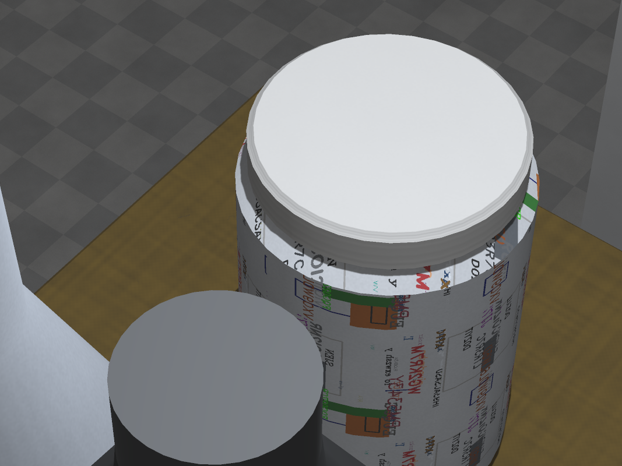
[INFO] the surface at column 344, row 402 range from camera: 56.5 cm
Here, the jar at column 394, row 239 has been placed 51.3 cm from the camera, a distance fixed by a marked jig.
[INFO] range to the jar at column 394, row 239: 51.3 cm
